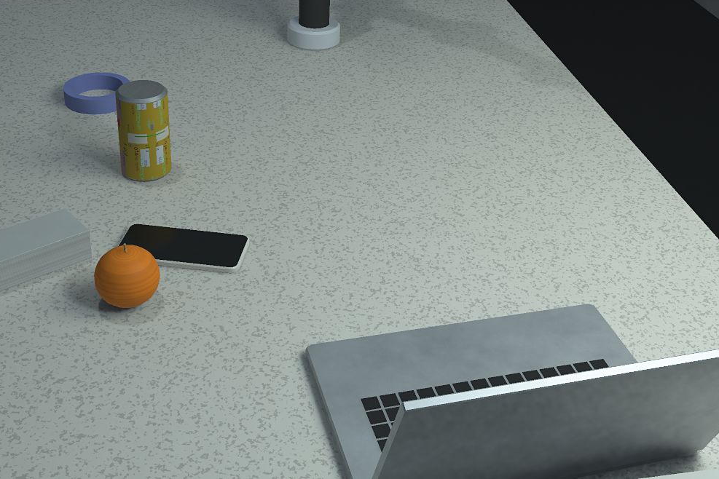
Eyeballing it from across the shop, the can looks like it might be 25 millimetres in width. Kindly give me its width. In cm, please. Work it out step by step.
Depth ≈ 131.7 cm
Opposite edges: (118, 132), (169, 128)
Apparent size = √((169 − 118)² + (132 − 128)²) = 51 px
Focal length ≈ 1010 px
True size = depth × apparent size / focal length = 131.7 × 51 / 1010 = 6.7 cm
